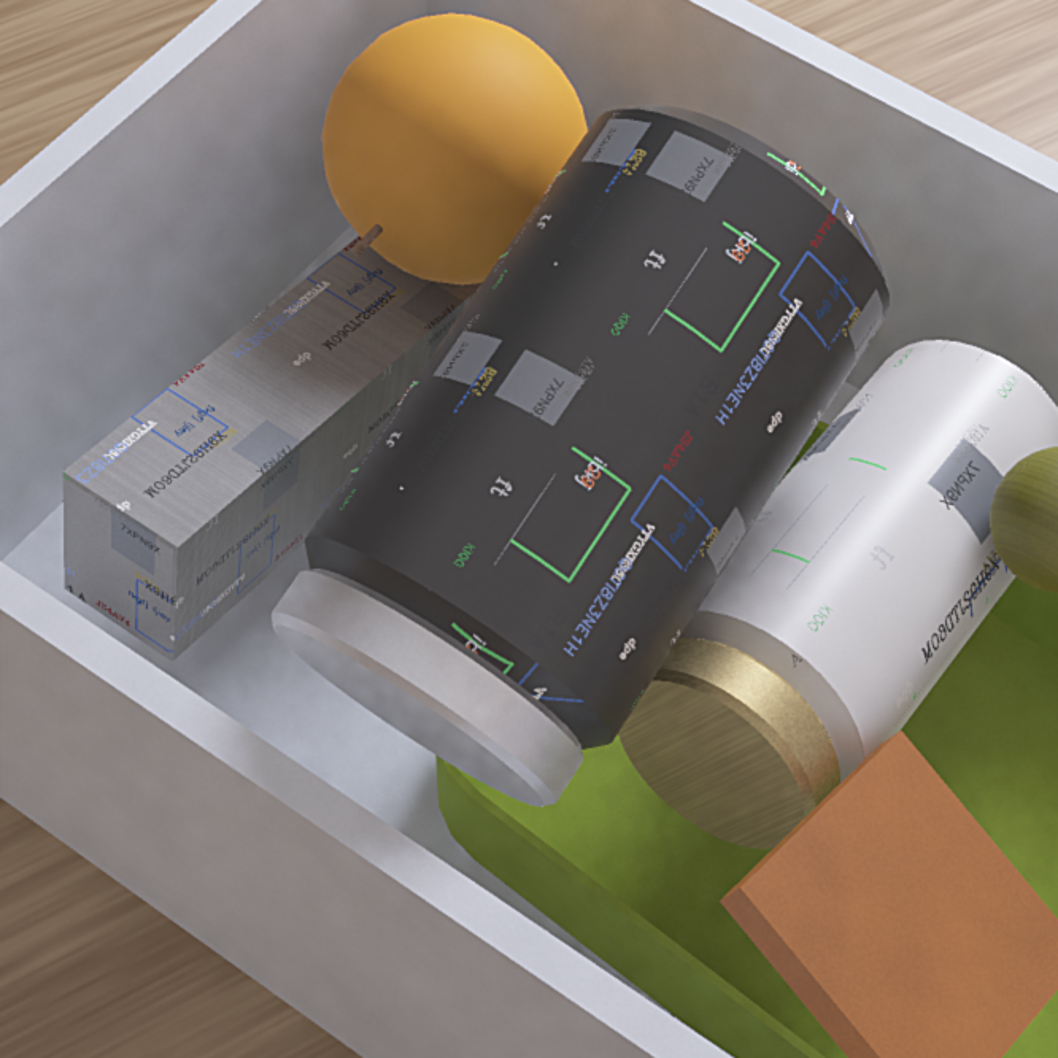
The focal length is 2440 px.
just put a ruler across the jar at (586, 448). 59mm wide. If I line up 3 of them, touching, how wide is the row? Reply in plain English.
That would be 177mm.
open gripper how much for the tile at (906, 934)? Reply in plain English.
49mm wide.
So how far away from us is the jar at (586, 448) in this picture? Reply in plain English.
381mm from the camera.
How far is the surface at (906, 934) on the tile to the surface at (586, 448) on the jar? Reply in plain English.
95mm
